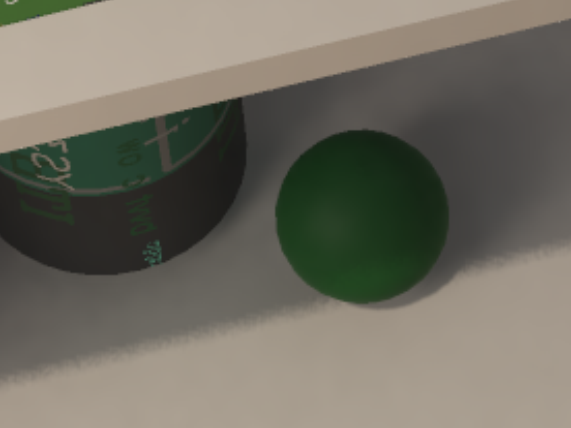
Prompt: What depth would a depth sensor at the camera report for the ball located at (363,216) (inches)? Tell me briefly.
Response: I'd say 31.4 inches.

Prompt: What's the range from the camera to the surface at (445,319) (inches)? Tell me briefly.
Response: It's about 32.5 inches away.

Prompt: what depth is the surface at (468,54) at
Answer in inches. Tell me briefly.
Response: Around 34 inches.

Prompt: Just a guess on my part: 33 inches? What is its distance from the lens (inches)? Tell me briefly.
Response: About 34 inches.

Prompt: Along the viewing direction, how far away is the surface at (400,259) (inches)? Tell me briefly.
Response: About 31.6 inches from the camera.

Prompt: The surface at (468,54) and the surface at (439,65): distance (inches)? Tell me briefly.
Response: roughly 0.3 inches

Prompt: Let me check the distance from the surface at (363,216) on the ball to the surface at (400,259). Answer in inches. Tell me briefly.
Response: Close to 0.5 inches.

